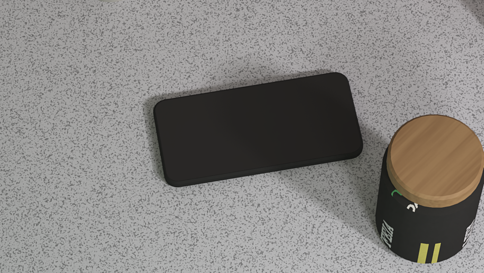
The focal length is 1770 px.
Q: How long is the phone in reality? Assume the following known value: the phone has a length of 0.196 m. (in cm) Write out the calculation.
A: True size ≈ 19.6 cm (as stated)
No estimate is needed, so the answer is 19.6 cm.
